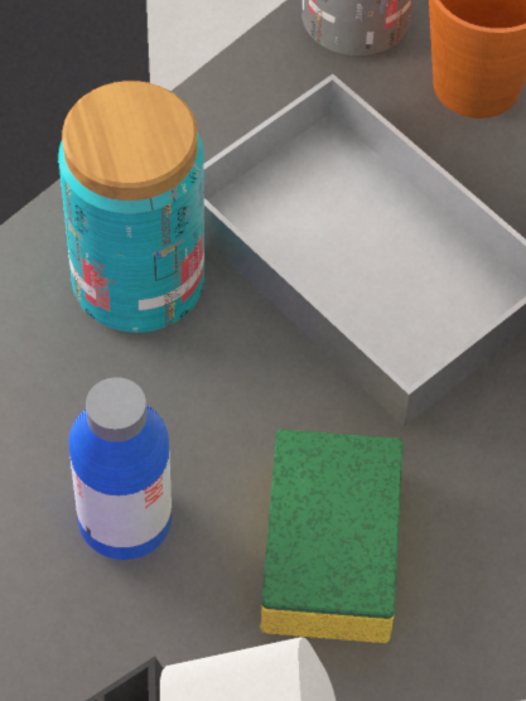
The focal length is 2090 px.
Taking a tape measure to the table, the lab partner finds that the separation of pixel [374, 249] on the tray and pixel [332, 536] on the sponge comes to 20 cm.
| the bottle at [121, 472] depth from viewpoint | 98.8 cm. |
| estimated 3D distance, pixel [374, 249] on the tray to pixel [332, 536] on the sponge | 20 cm. |
